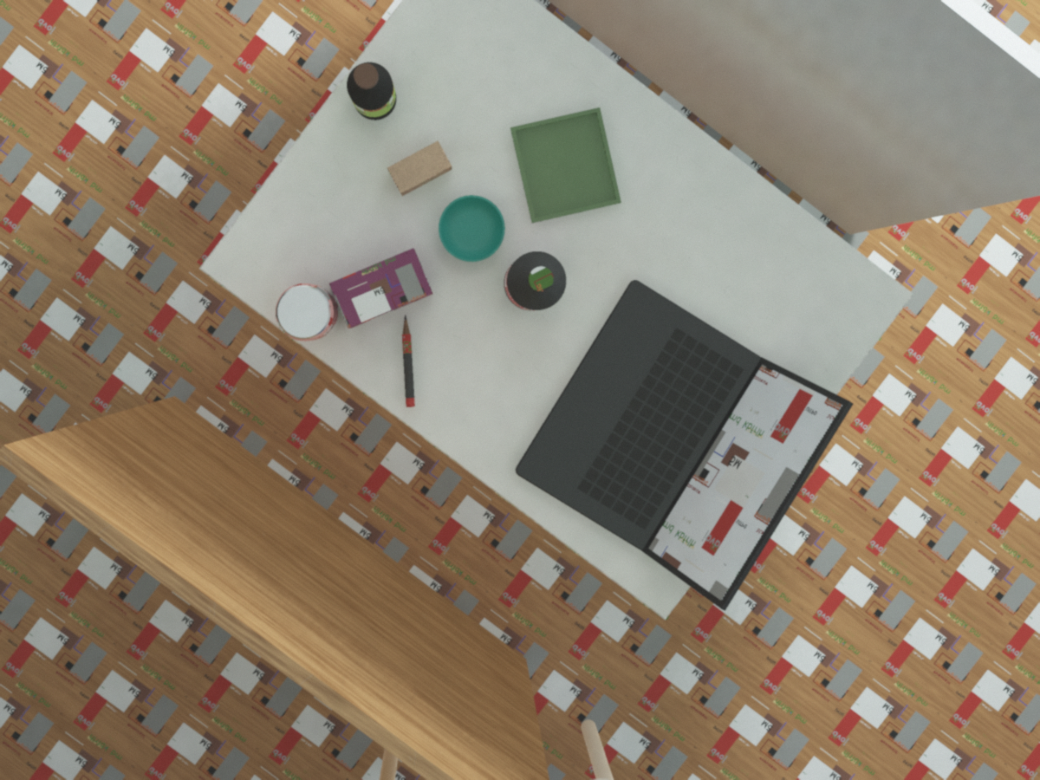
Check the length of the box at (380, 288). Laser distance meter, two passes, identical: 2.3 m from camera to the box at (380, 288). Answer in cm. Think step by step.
Depth ≈ 230.0 cm (given)
Endpoints: (339, 306), (423, 270)
Size in pixels = √((423 - 339)² + (306 - 270)²) = 91 px
Focal length ≈ 1720 px
True size = depth · size in pixels / focal length = 230.0 · 91 / 1720 = 12.2 cm
